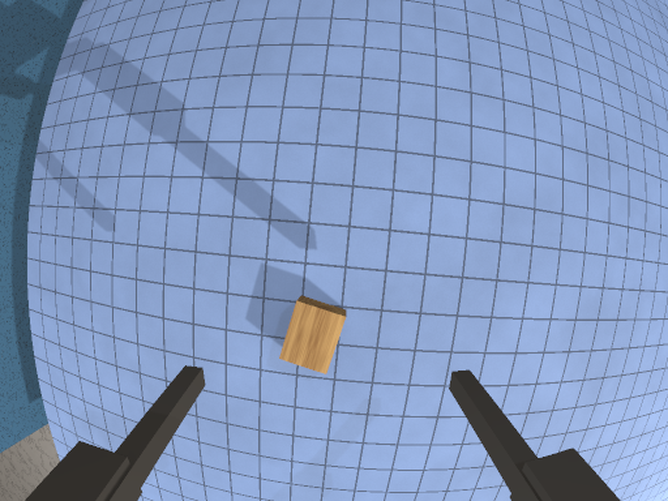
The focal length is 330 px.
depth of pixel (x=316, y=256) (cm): 18.6
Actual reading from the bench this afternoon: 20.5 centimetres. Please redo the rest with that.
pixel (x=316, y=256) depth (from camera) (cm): 20.5
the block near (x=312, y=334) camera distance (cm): 18.9
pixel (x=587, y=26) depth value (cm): 18.4
